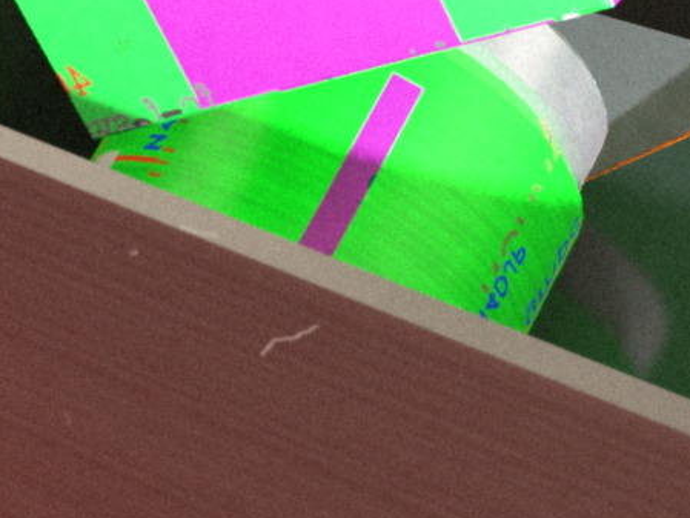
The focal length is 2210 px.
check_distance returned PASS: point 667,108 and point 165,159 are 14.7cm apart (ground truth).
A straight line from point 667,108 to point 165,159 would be 14.7cm long.
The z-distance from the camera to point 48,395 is 34cm.
